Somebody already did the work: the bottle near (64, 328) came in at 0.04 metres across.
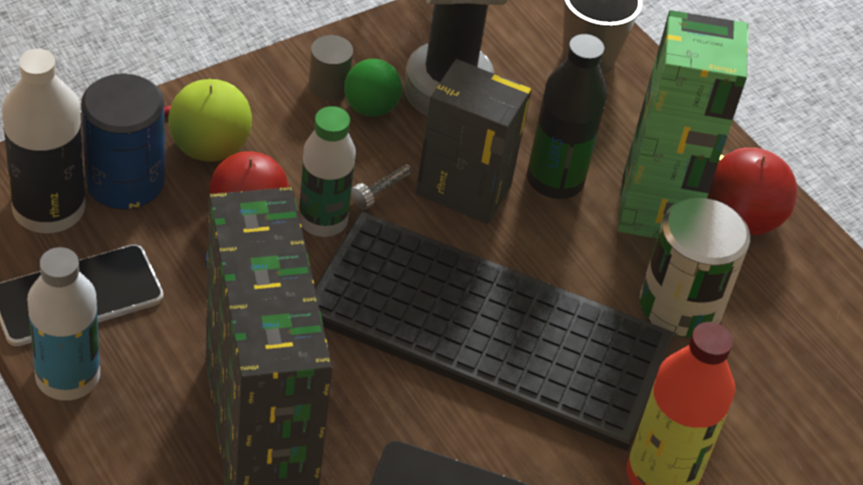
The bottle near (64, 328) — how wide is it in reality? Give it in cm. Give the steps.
Real span = 4.0 cm (given)
No estimate is needed, so the answer is 4.0 cm.
